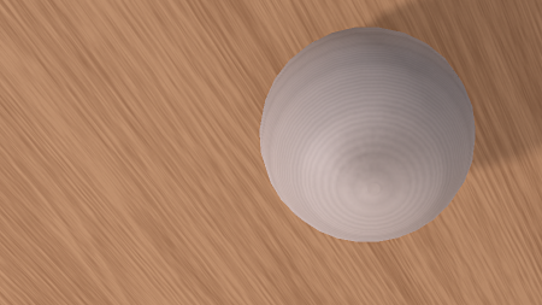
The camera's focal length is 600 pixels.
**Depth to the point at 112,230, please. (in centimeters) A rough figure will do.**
20

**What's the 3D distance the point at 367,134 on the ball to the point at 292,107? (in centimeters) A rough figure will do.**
2

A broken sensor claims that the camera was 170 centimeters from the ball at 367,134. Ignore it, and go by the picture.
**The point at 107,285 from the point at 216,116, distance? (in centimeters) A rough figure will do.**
8

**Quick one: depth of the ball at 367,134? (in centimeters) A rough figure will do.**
12

